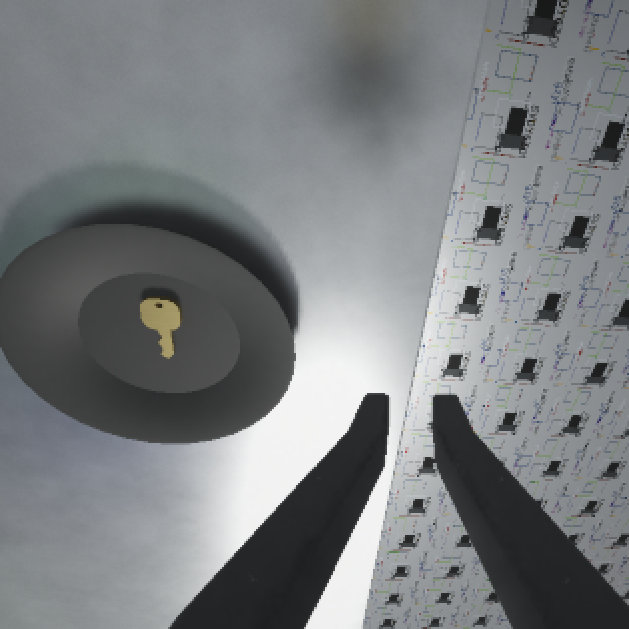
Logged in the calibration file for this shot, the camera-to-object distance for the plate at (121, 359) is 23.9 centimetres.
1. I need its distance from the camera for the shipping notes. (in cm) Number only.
23.9
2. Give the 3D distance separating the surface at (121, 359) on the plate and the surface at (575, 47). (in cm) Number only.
65.3
